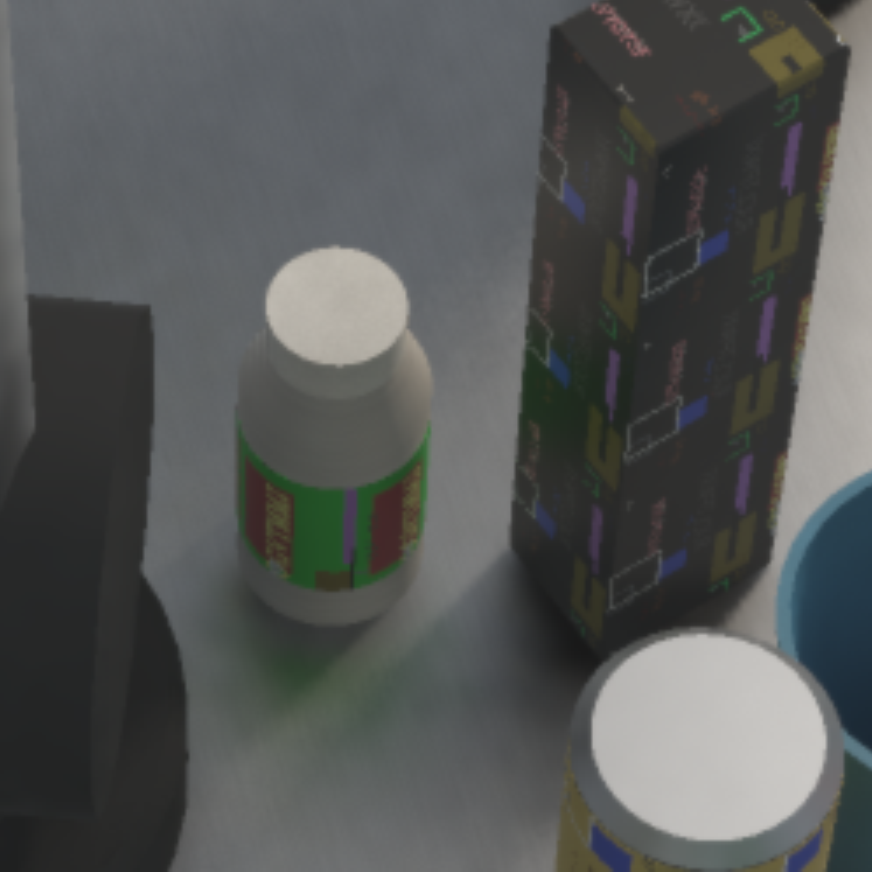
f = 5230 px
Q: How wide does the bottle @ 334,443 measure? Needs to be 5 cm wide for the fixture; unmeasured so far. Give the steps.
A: Depth ≈ 112.3 cm
Edges: (239, 437), (428, 437)
Span in pixels = 428 - 239 = 189 px
Physical span = depth × span in pixels / focal length = 112.3 × 189 / 5230 = 4.1 cm
